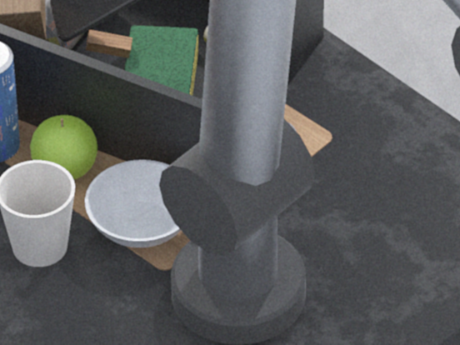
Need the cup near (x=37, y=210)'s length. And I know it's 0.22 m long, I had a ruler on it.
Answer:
0.22 m
